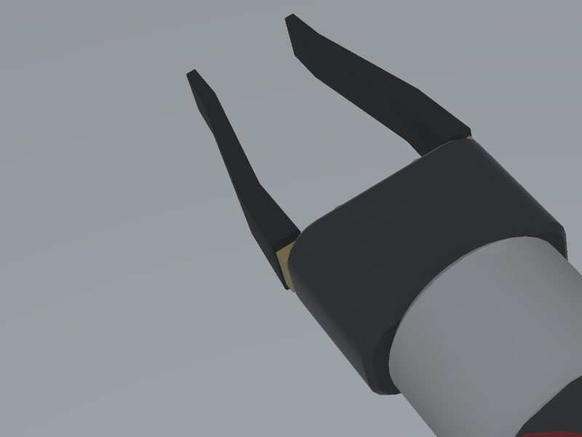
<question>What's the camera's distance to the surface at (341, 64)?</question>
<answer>604 millimeters.</answer>
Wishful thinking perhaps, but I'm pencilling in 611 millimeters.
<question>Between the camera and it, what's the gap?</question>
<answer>604 millimeters.</answer>
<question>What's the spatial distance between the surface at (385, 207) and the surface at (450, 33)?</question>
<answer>417 millimeters.</answer>
